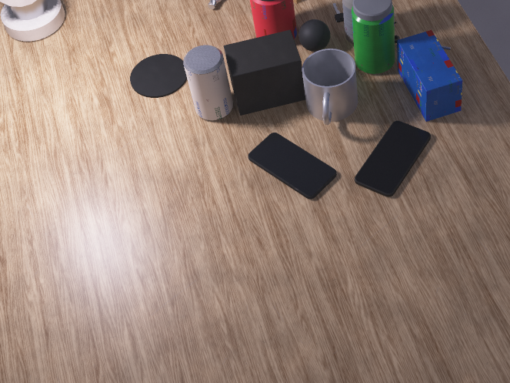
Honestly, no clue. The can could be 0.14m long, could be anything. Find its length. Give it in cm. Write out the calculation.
Depth ≈ 165.2 cm
Opposite edges: (199, 45), (218, 119)
Size in the image = √((218 - 199)² + (119 - 45)²) = 76 px
Focal length ≈ 990 px
Real size = depth × size in the image / focal length = 165.2 × 76 / 990 = 12.7 cm
